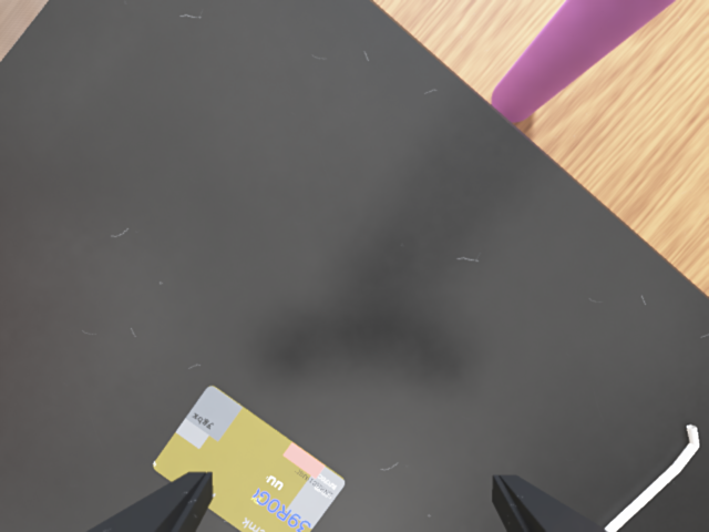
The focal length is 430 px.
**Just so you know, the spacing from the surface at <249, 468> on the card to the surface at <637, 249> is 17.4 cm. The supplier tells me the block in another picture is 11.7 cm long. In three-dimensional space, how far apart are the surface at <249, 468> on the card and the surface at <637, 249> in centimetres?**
17.4 cm

